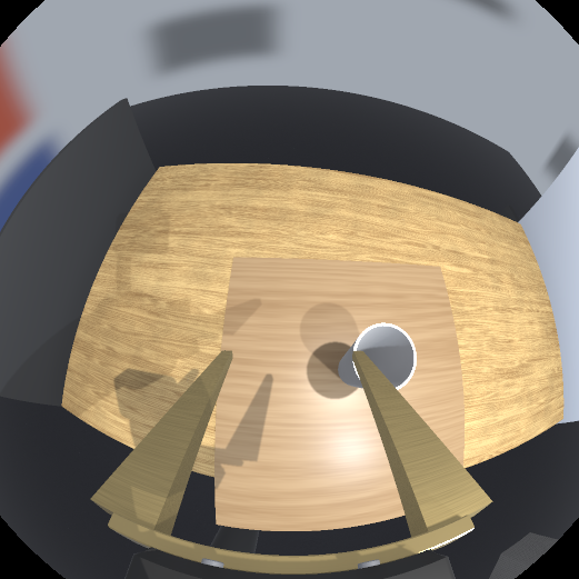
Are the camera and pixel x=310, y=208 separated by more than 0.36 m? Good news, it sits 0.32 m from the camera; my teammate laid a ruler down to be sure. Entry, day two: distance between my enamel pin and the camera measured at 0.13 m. No
